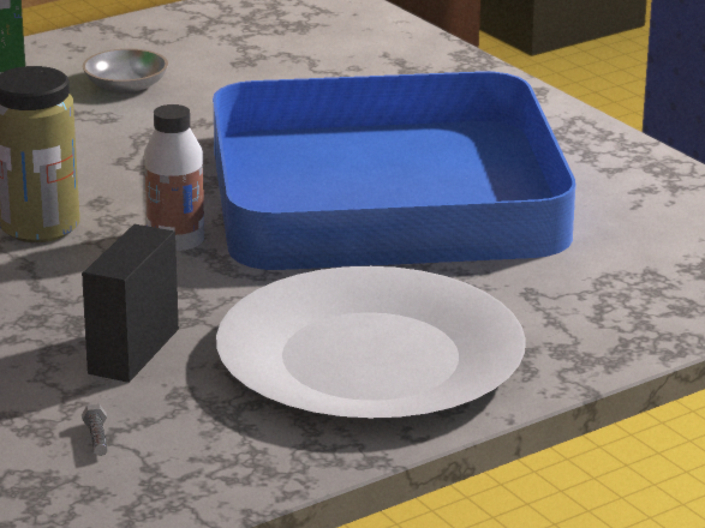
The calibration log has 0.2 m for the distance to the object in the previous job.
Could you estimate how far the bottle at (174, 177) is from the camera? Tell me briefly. The distance from the camera to the bottle at (174, 177) is 1.82 m.
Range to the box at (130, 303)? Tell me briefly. The box at (130, 303) is at a depth of 1.63 m.
